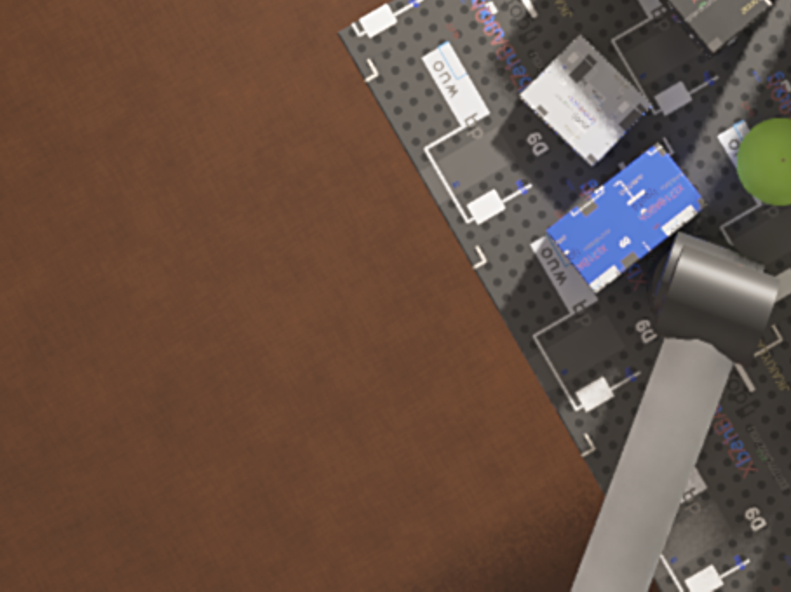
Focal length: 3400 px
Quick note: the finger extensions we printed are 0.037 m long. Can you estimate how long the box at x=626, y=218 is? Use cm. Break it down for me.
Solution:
Distance ≈ 284.0 cm
Endpoints: (570, 262), (682, 174)
Size in the image = √((682 − 570)² + (262 − 174)²) = 142 px
True size = distance × size in the image ÷ focal length = 284.0 × 142 ÷ 3400 = 11.9 cm
